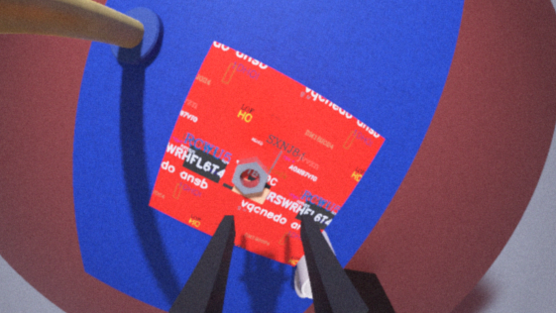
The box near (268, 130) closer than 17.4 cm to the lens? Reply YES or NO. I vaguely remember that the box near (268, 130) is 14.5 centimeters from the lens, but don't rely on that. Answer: NO
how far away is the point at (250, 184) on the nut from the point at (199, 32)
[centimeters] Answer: The Euclidean distance from the point at (250, 184) on the nut to the point at (199, 32) measures 22.5 cm.
